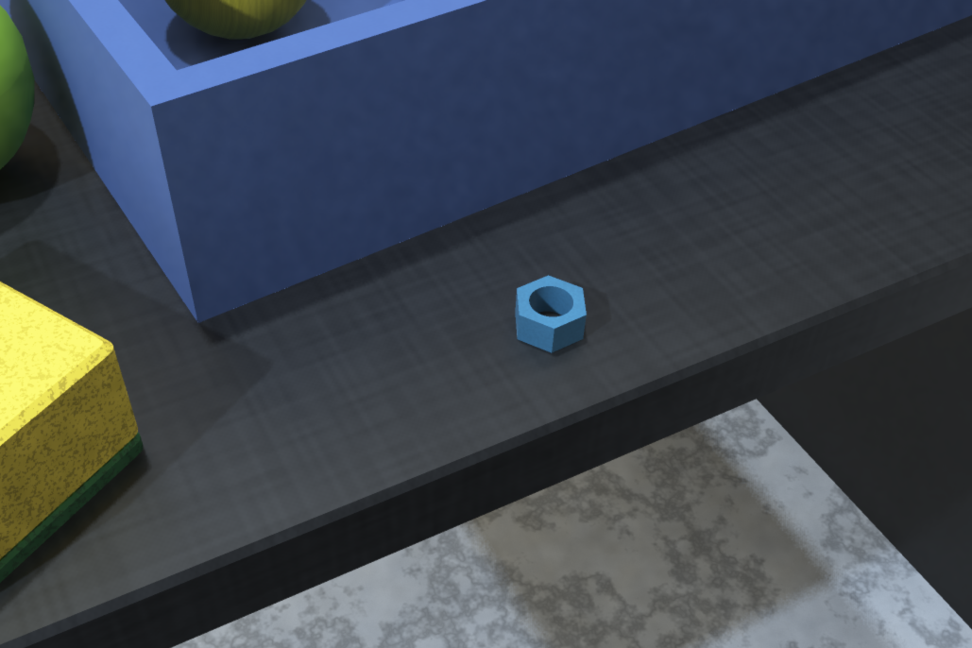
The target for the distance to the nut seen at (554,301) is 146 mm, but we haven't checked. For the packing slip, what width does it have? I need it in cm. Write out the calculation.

Distance from the camera ≈ 32.0 cm
Opposite edges: (515, 314), (586, 314)
Apparent span = 586 - 515 = 71 px
Focal length ≈ 1120 px
Real span = distance from the camera · apparent span / focal length = 32.0 · 71 / 1120 = 2.0 cm
